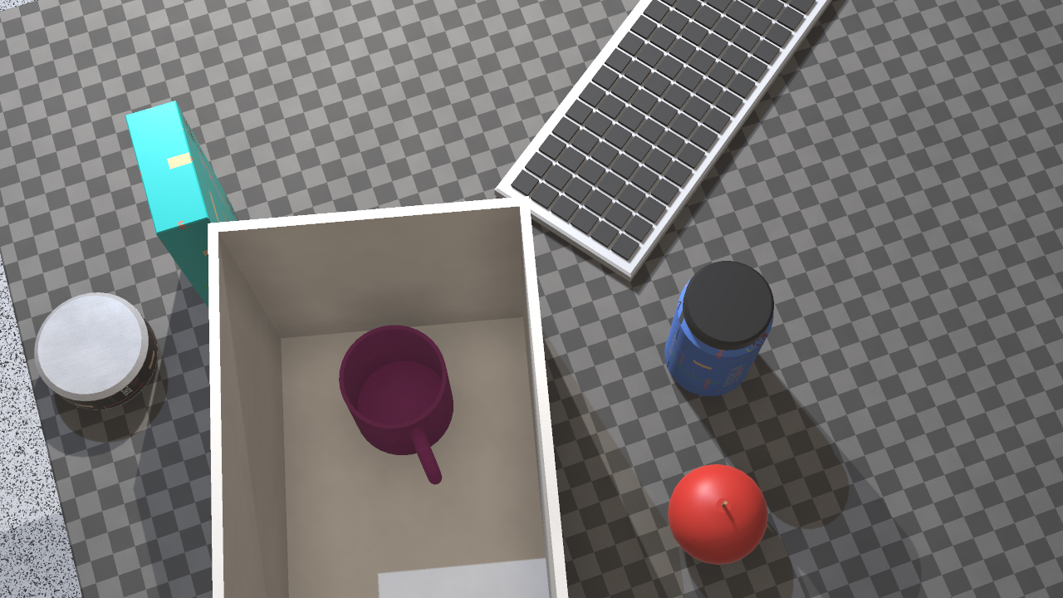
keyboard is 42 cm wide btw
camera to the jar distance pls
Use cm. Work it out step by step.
Real size ≈ 6.4 cm
Edge pixels: (677, 308), (760, 349)
Size in pixels = √((760 − 677)² + (349 − 308)²) = 93 px
Focal length ≈ 1350 px
Depth = focal length × real size / size in pixels = 1350 × 6.4 / 93 = 92.9 cm
